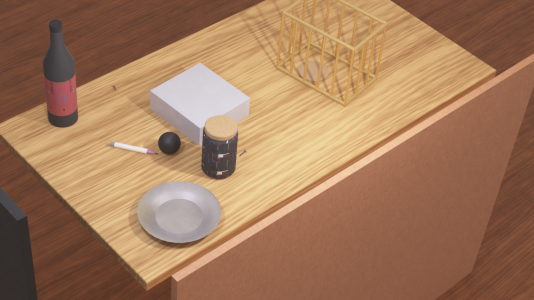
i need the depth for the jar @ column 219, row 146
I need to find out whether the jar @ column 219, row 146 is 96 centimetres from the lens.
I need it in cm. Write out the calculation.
Real span ≈ 15.9 cm
Edge pixels: (218, 178), (221, 115)
Apparent span = √((221 − 218)² + (178 − 115)²) = 63 px
Focal length ≈ 1030 px
Depth = focal length × real span ÷ apparent span = 1030 × 15.9 ÷ 63 = 260.0 cm
